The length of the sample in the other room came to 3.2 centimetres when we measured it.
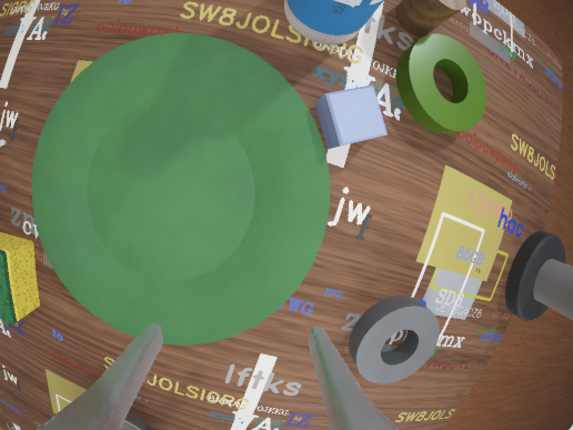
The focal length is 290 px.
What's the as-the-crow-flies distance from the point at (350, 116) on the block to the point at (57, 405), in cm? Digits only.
37.9
